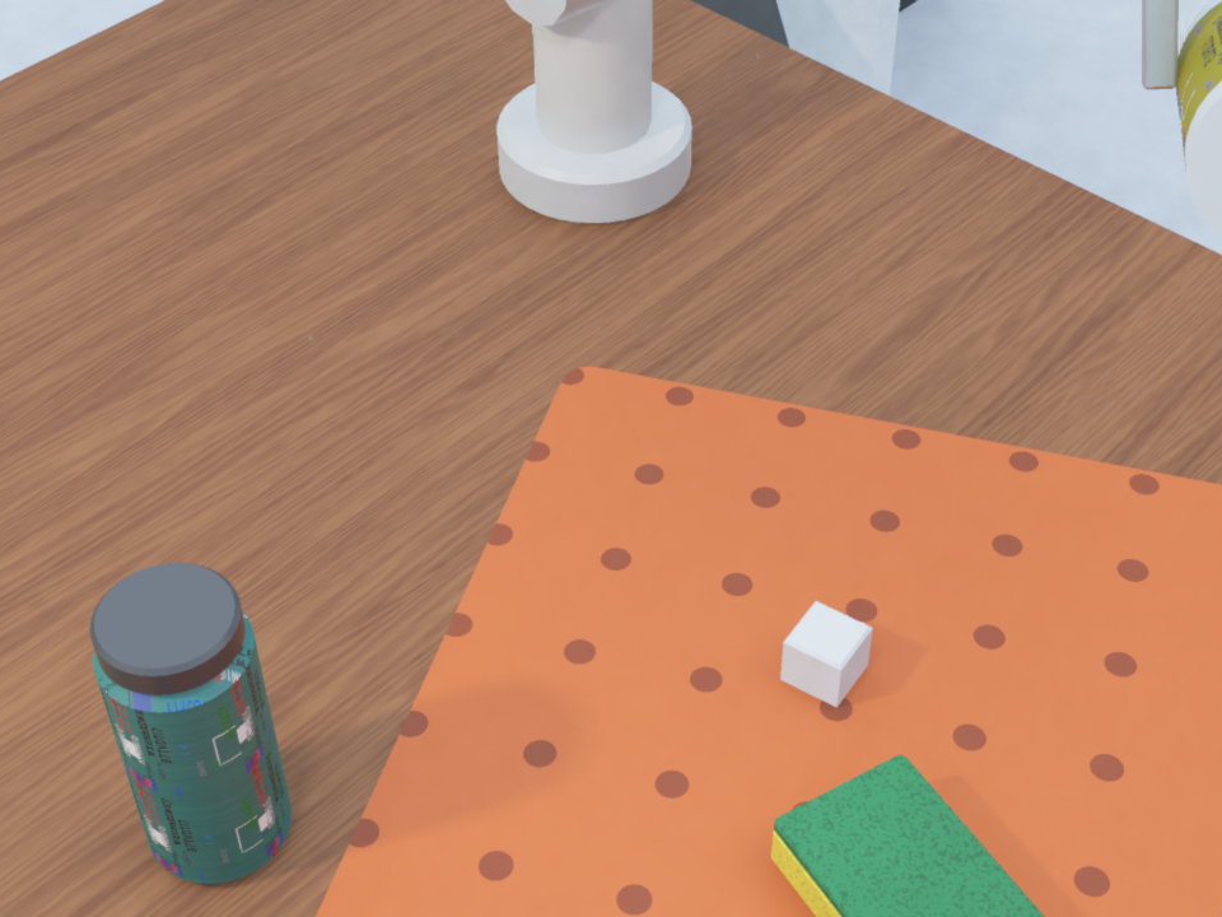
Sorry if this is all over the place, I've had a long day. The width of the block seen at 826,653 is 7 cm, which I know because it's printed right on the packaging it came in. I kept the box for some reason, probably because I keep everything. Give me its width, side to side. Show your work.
Actual size = 7.0 cm (given)
Answer: 7.0 cm
